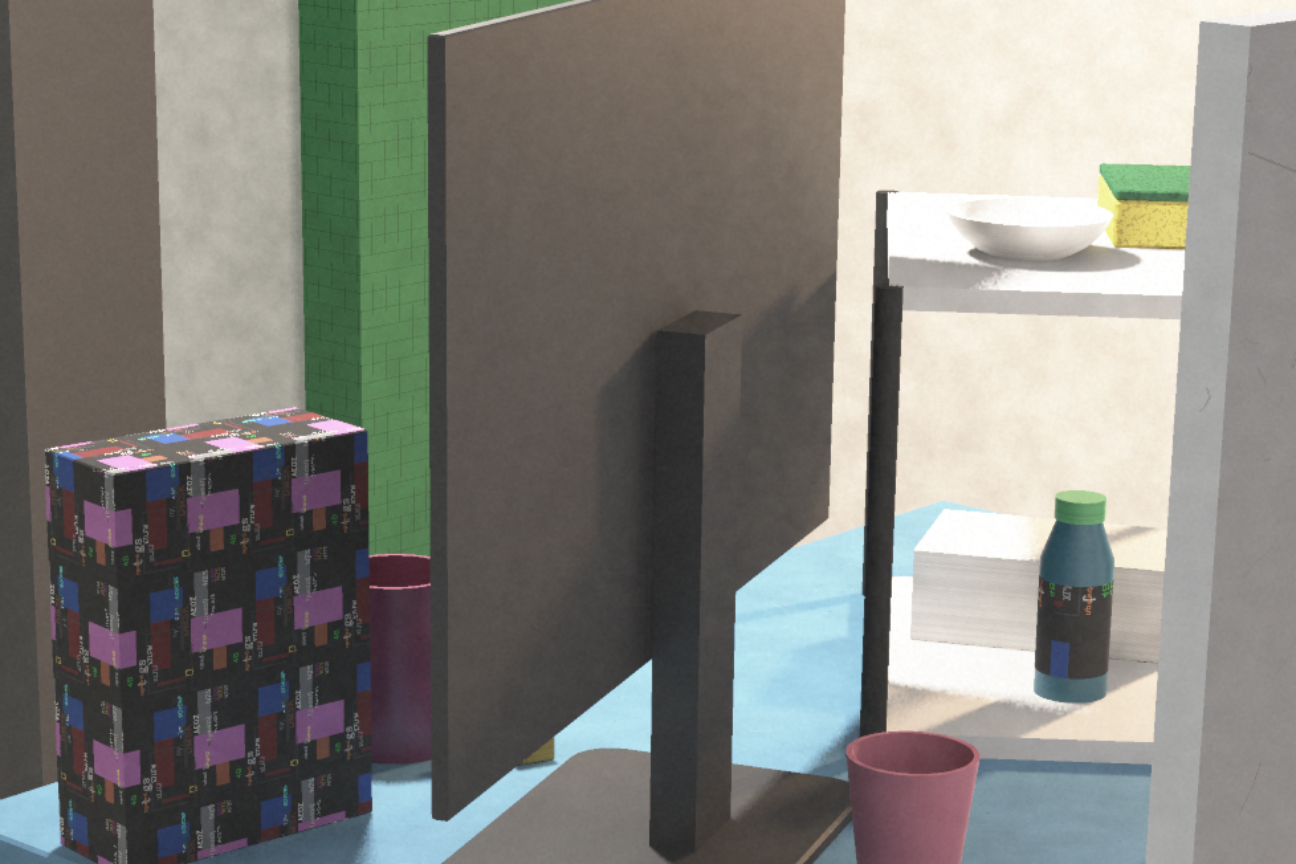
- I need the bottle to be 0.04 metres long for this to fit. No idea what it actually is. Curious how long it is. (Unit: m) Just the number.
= 0.13
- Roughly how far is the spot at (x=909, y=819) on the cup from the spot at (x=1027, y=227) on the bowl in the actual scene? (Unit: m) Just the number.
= 0.4
